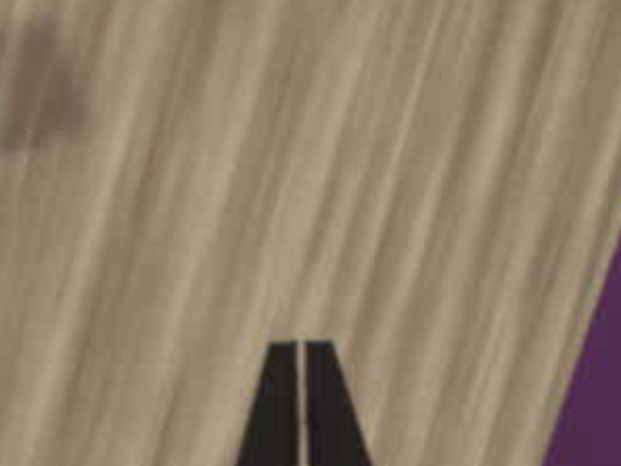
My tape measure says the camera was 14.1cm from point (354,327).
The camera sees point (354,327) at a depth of 14.1cm.
